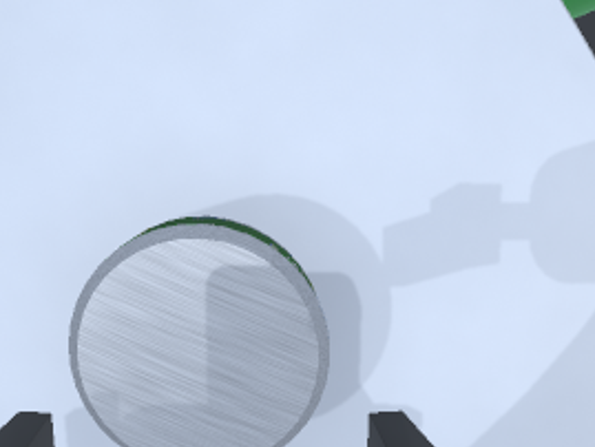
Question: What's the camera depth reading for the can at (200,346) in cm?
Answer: 21.4

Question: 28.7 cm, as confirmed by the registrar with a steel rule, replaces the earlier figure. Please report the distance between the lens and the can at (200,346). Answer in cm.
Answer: 28.7

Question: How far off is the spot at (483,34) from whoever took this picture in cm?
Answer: 32.7

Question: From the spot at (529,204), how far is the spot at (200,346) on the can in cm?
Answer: 17.6

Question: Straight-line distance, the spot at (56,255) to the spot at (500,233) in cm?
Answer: 22

